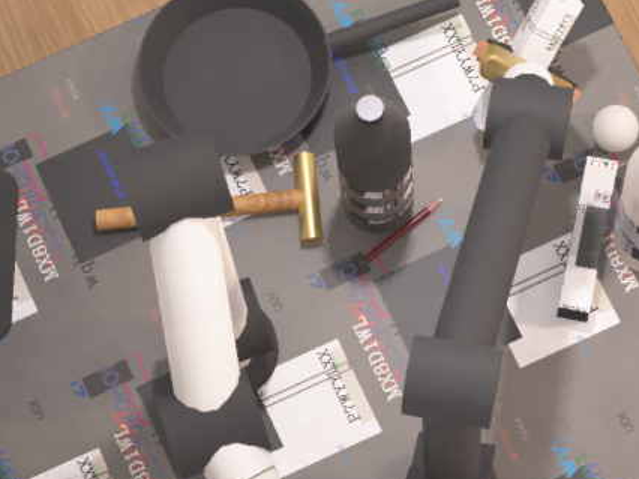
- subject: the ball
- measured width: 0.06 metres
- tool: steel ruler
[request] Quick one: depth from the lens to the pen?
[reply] around 3.39 metres
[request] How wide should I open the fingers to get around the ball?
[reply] 0.06 metres
